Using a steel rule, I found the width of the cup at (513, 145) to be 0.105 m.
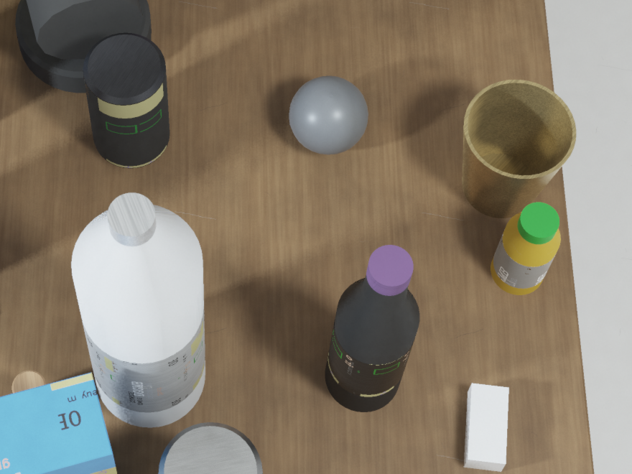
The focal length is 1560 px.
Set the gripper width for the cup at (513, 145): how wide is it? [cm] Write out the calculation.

Physical size = 10.5 cm (as stated)
So the width is 10.5 cm.
